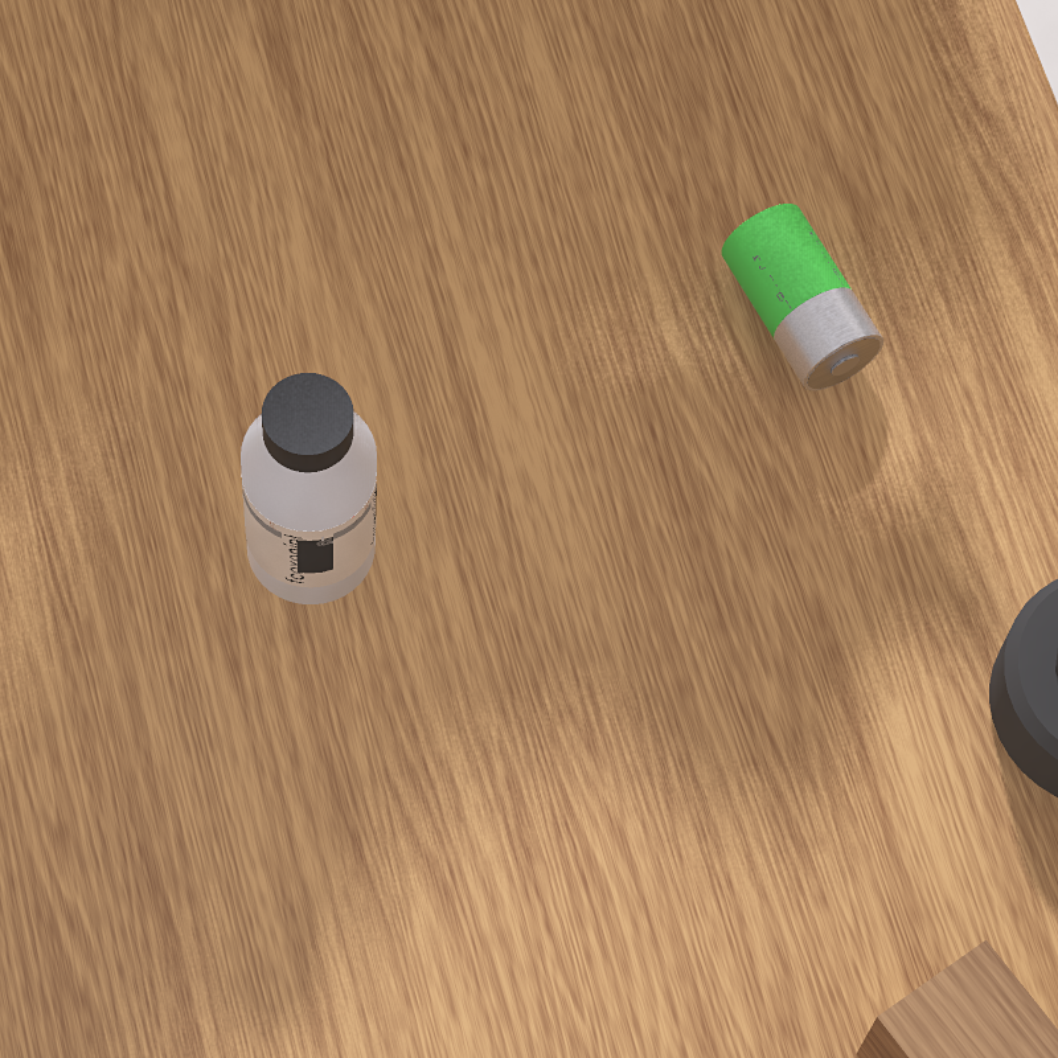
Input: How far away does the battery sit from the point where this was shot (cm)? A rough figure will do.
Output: 111 centimetres
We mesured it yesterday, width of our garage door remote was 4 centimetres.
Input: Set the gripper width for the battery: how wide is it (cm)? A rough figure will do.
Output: 3 centimetres
